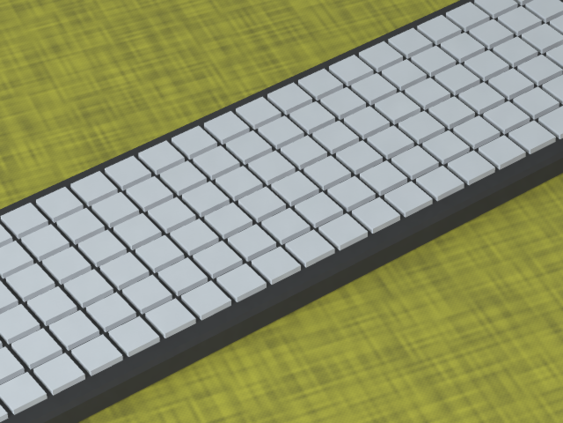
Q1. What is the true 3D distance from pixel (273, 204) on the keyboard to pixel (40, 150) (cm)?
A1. 13.3cm.

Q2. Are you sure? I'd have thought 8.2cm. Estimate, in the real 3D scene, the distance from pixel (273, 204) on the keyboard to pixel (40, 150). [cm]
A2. 13.3cm.

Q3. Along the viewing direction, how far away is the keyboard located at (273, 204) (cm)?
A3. 96.1cm.

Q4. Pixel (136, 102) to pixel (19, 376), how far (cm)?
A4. 21.3cm.

